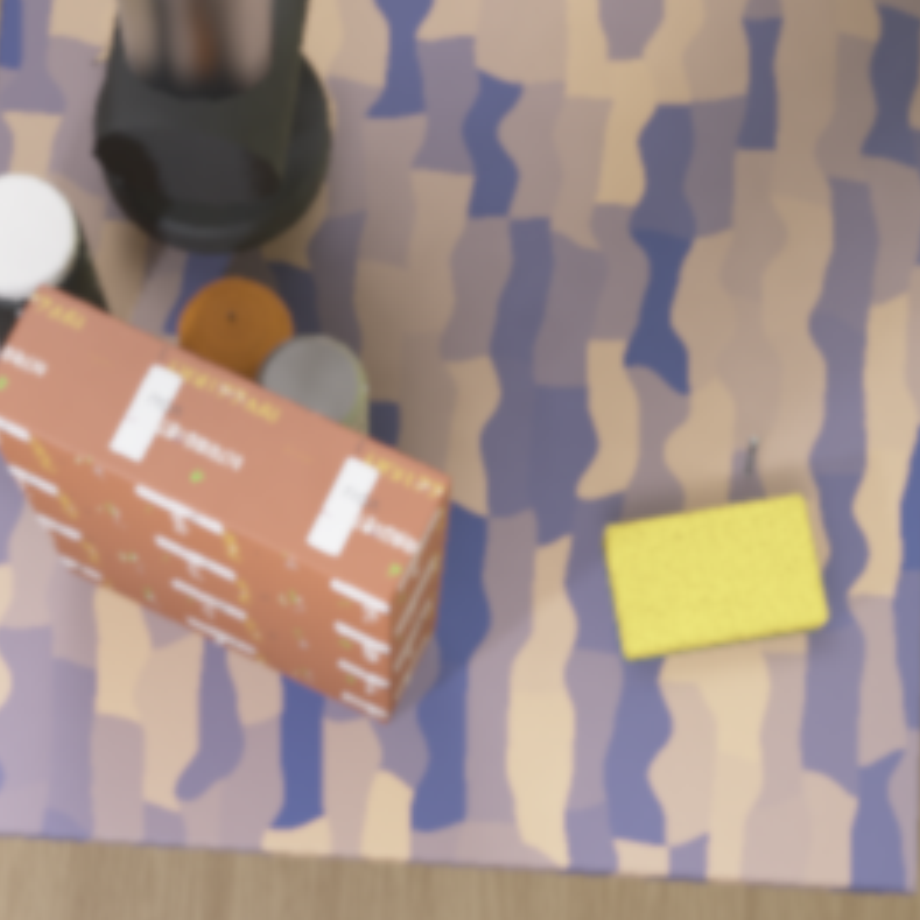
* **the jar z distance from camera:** 117 cm
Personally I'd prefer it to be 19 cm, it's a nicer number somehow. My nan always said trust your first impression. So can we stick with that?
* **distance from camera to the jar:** 117 cm
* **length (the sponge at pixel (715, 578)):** 11 cm
